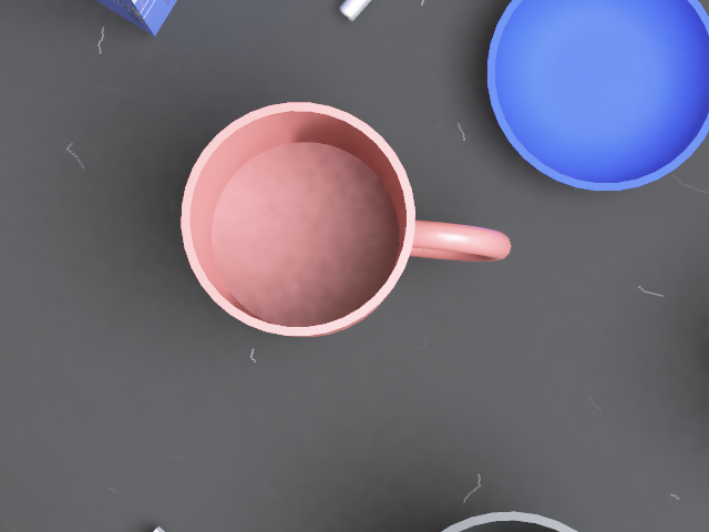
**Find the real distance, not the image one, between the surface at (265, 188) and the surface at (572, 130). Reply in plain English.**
roughly 12 cm

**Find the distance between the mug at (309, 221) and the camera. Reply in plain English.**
It's roughly 72 cm from the lens.

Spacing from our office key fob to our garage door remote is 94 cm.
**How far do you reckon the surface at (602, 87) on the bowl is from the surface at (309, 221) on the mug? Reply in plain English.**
I'd say 13 cm.

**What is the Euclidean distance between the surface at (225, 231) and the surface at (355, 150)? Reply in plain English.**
Around 6 cm.

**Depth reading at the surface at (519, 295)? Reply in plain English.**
The camera is 72 cm from the surface at (519, 295).

